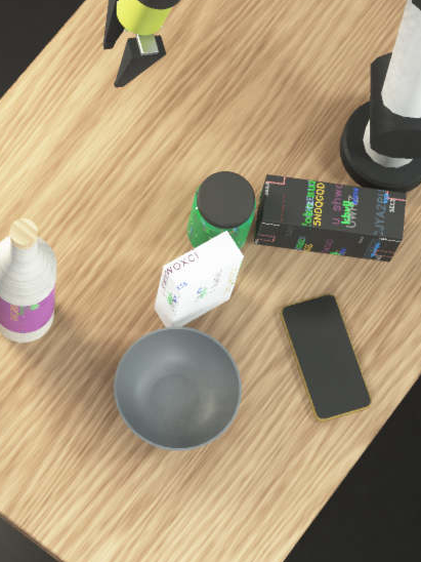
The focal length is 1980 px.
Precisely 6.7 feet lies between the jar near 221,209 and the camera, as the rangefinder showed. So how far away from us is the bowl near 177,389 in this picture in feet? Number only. 6.8
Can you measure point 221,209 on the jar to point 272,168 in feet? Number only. 0.5
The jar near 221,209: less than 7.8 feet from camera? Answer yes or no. yes
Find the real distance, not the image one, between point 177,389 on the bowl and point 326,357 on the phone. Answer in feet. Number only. 0.5
